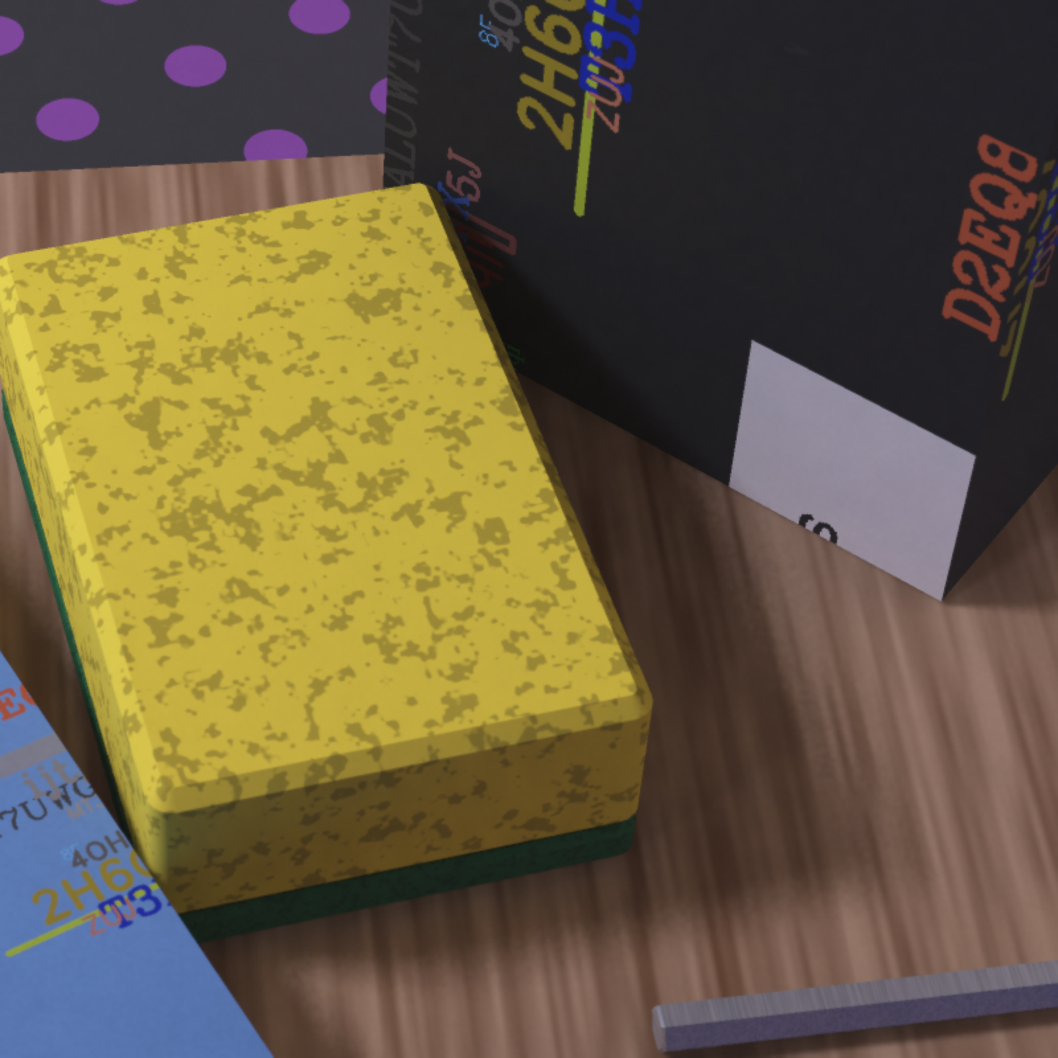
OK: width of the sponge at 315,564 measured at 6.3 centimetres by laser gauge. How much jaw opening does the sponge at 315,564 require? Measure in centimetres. 6.3 centimetres
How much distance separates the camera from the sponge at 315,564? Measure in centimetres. approx. 40.5 centimetres
